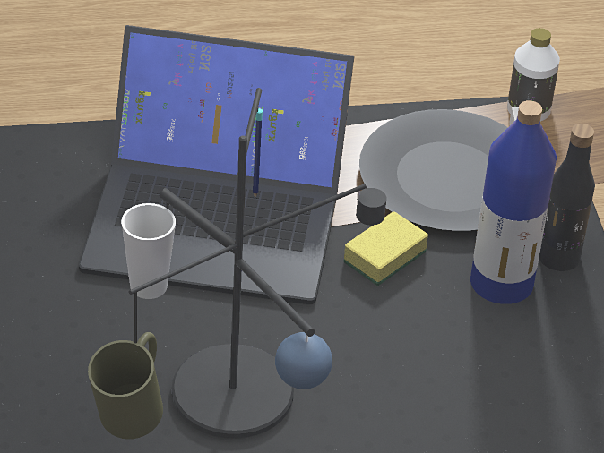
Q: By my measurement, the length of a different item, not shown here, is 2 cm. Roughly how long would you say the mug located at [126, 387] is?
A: 12 cm
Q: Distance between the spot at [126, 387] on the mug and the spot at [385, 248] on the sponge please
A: 49 cm
